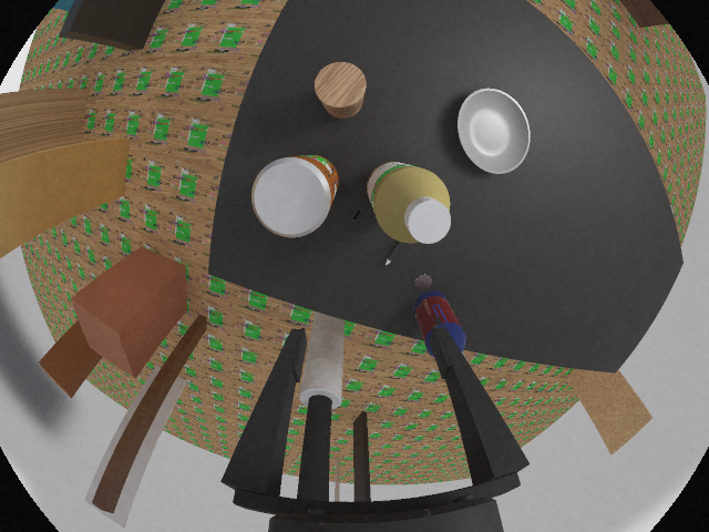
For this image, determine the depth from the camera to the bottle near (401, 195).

17.5 centimetres

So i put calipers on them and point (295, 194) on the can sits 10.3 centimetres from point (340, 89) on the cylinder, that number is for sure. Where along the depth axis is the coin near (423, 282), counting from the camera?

34.1 centimetres

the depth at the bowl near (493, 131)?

24.5 centimetres

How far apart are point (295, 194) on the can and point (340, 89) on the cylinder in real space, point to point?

10.3 centimetres

